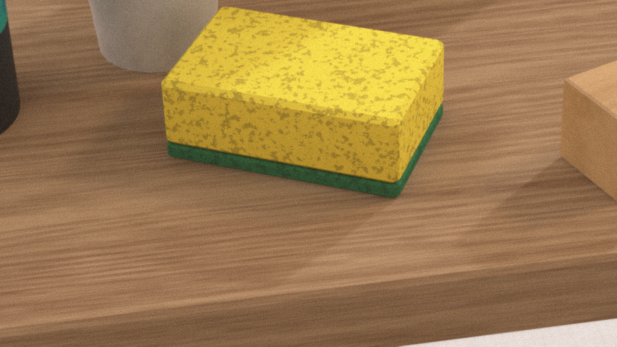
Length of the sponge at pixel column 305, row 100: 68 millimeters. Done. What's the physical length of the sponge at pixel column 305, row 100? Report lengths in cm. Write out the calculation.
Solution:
True size = 6.8 cm (as stated)
So the length is 6.8 cm.
